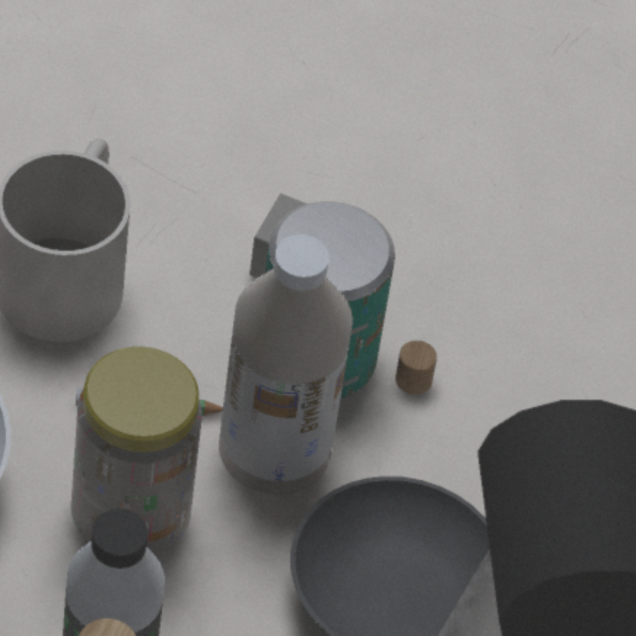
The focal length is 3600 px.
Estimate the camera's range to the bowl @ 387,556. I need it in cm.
211

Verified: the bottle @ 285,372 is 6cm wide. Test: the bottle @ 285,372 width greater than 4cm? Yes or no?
yes

